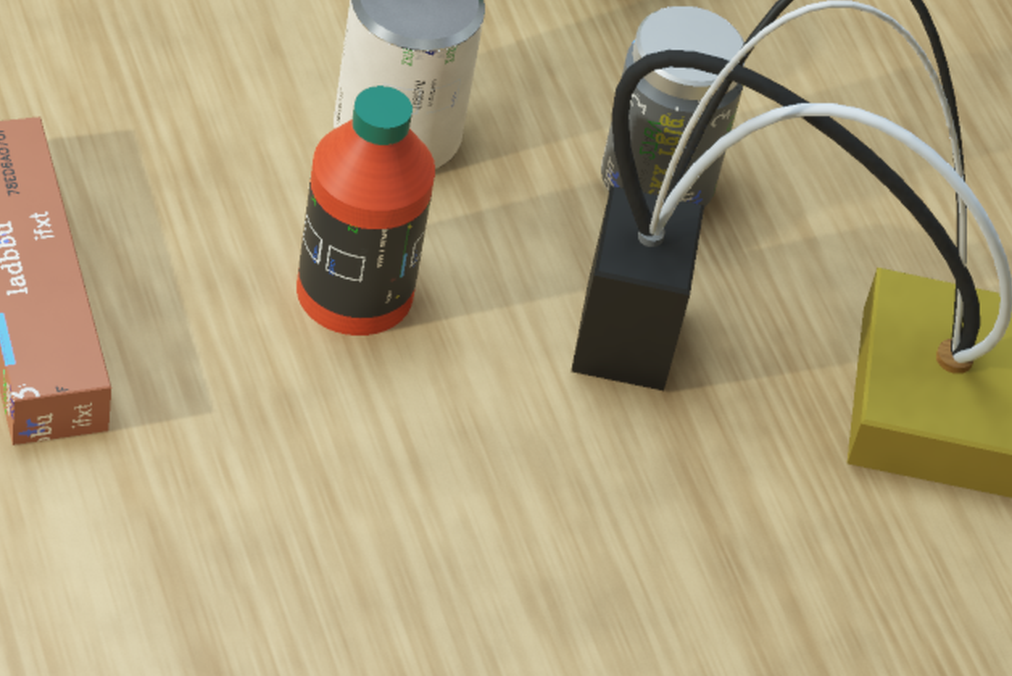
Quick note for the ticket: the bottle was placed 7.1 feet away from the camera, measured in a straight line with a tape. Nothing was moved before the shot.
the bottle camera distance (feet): 7.1
